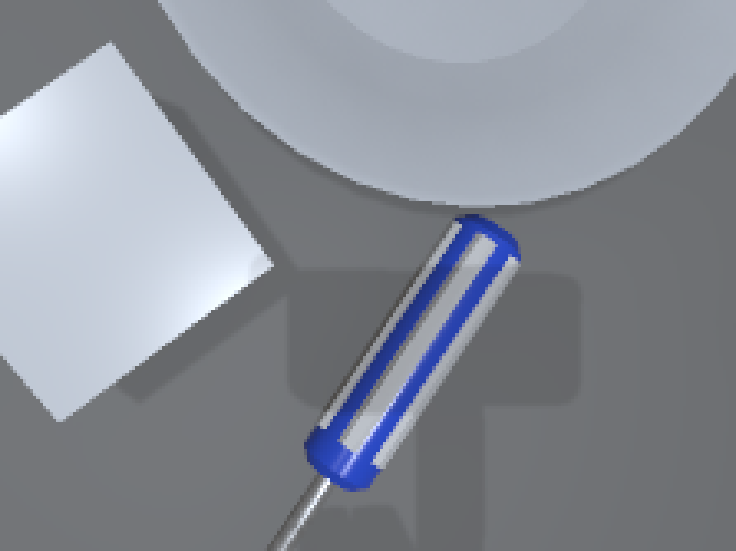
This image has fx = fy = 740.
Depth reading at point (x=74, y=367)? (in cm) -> around 13.9 centimeters
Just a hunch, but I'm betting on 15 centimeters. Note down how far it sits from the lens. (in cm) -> around 13.9 centimeters
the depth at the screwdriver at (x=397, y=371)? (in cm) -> around 18.7 centimeters
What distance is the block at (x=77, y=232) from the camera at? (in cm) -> around 13.7 centimeters
